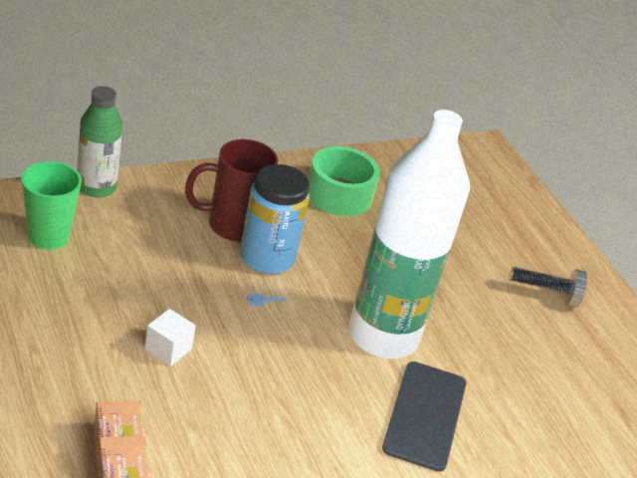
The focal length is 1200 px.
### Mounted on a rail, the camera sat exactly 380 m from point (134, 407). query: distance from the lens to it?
380 m can't be right. It looks like about 1.23 m.

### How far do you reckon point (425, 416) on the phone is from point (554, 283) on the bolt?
Approximately 0.3 m.

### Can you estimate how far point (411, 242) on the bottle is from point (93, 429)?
Approximately 0.39 m.

